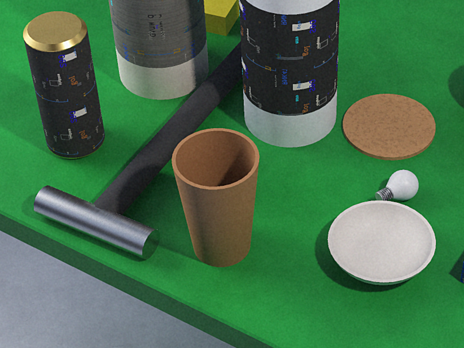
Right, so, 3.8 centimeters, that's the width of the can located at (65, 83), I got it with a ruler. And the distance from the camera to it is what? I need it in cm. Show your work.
Actual span ~ 3.8 cm, as given
Endpoints: (35, 90), (95, 78)
Apparent span = sqrt((95 - 35)**2 + (90 - 78)**2) = 61 px
Focal length ~ 1130 px
Depth = focal length * actual span / apparent span = 1130 * 3.8 / 61 = 70.4 cm
